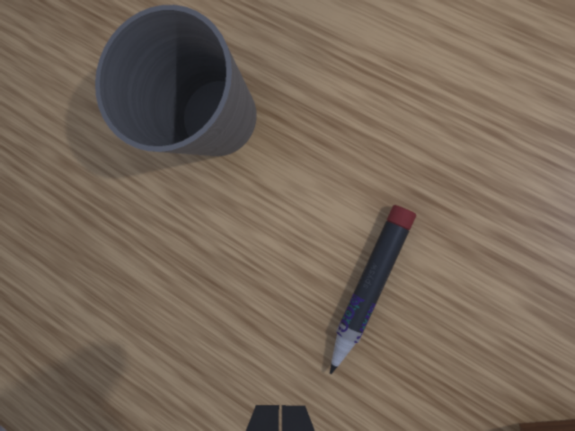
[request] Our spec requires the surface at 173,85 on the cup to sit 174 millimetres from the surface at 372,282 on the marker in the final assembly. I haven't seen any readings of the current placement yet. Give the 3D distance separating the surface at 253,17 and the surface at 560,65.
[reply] 213 millimetres
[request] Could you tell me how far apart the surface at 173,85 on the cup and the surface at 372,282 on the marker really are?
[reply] 194 millimetres
